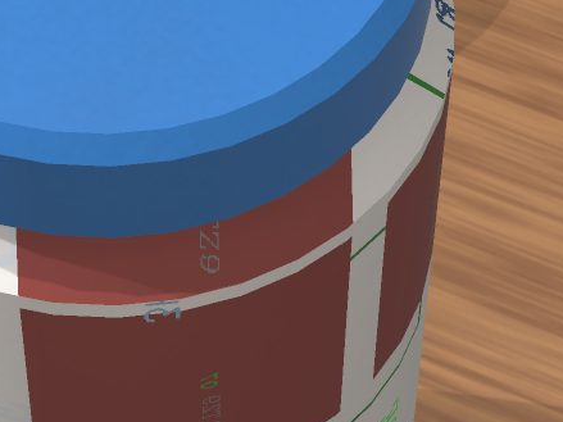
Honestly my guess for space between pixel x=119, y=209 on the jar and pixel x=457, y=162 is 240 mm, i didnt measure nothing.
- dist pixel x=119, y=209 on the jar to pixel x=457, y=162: 166 mm
